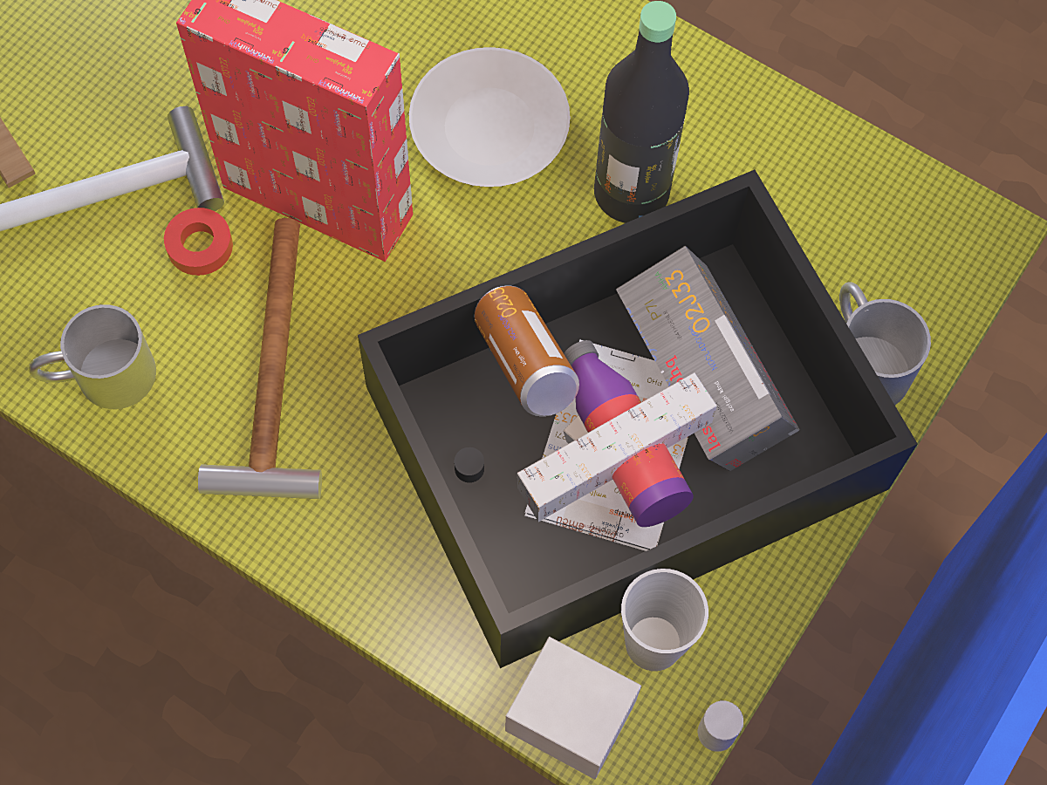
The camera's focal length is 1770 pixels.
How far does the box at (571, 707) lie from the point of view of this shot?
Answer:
It's roughly 1.5 m from the lens.
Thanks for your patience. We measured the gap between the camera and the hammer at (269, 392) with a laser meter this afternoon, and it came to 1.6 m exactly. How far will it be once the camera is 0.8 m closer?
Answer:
It works out to 0.8 m.
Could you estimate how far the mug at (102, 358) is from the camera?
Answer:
1.63 m.
